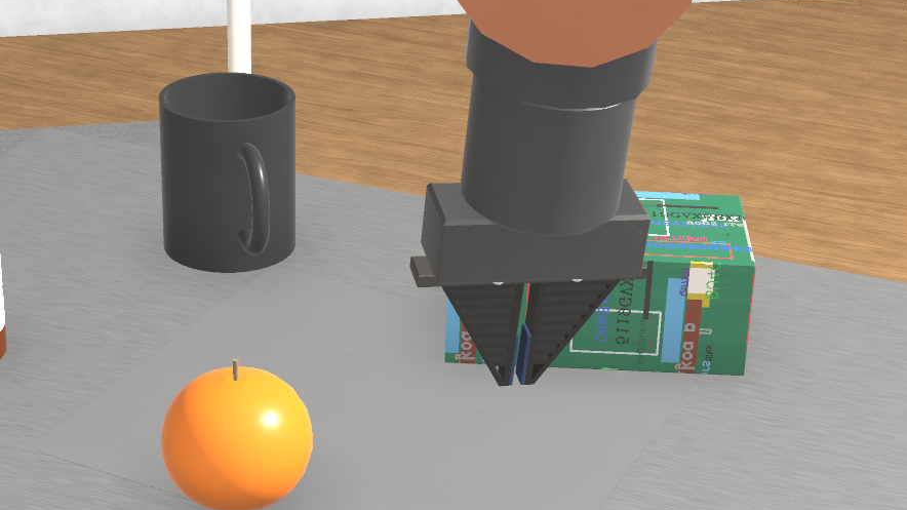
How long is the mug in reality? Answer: 0.122 m
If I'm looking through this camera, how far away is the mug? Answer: 1.109 m
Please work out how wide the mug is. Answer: 0.076 m
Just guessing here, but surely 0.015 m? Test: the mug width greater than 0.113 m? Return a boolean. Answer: false
